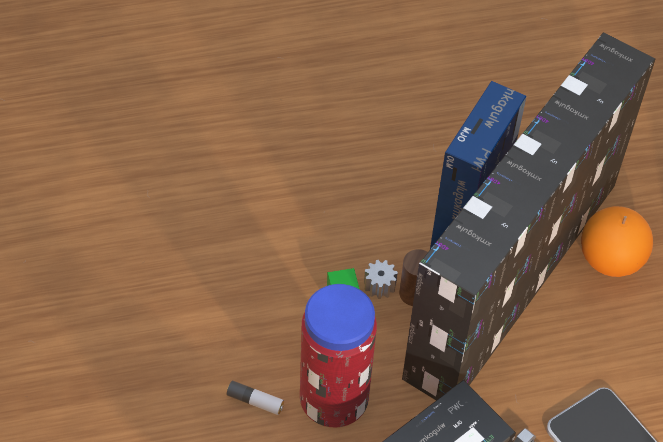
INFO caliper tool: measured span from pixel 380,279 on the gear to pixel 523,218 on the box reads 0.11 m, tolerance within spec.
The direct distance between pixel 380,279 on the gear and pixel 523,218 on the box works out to 0.11 m.
